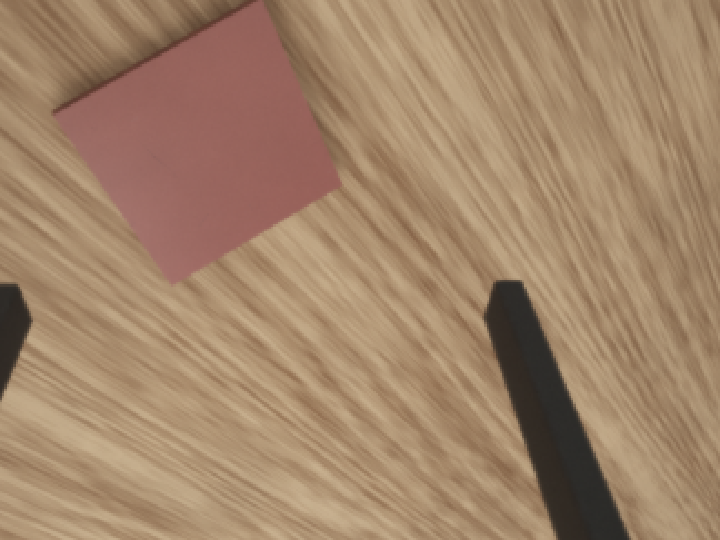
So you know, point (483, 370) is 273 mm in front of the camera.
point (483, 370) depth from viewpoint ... 273 mm.
